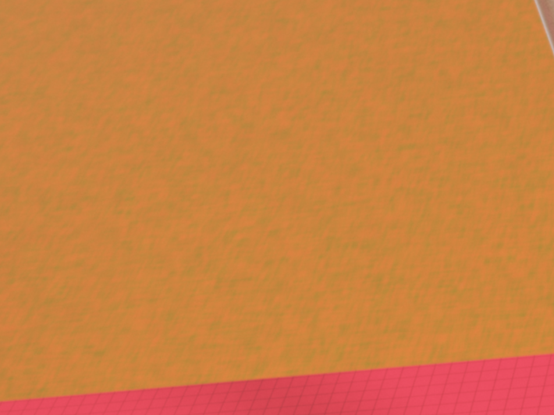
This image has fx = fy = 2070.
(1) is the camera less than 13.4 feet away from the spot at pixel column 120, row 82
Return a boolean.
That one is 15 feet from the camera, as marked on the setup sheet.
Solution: False
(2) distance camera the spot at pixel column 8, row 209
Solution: 13.7 feet
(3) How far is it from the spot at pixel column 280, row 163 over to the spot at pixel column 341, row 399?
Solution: 7.9 feet
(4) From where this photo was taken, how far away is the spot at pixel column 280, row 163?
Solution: 13.2 feet
